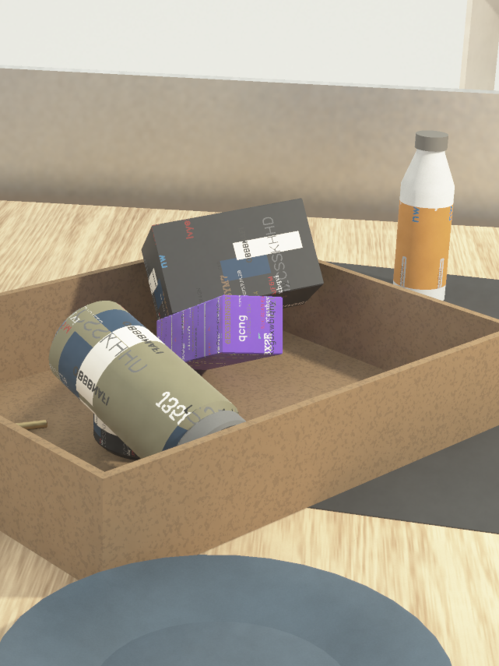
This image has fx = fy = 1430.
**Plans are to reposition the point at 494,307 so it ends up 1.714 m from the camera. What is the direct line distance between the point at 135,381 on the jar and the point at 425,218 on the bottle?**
~0.478 m

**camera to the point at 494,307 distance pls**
~1.341 m

